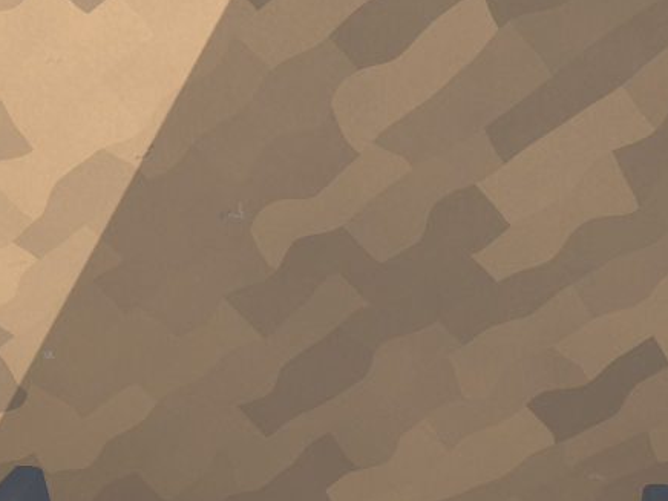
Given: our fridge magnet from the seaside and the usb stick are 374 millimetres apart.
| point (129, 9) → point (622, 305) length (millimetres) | 93 |
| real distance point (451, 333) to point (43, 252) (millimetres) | 73 |
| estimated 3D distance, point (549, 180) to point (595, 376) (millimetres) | 39 |
